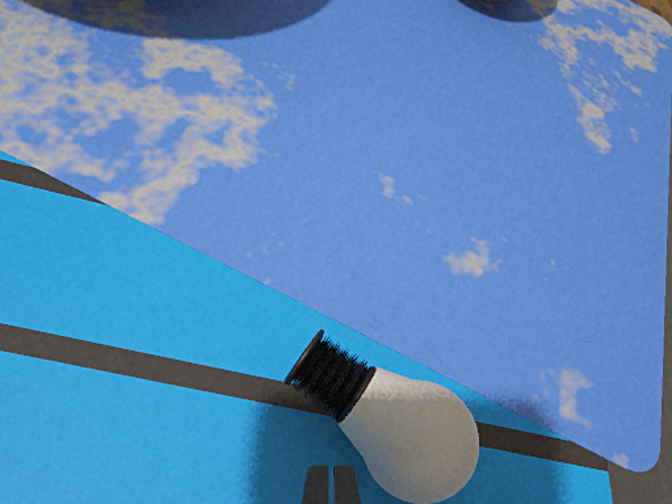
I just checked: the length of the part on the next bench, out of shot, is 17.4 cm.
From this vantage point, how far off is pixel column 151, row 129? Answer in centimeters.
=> 17.6
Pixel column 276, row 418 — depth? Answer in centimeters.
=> 13.9
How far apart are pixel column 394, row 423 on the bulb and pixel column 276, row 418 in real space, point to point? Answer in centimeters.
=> 3.4
